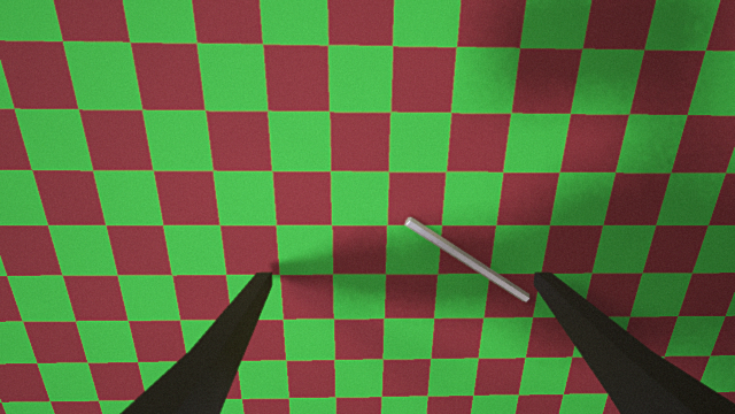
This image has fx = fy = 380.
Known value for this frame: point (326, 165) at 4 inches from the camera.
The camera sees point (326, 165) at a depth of 4 inches.
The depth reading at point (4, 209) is 4 inches.
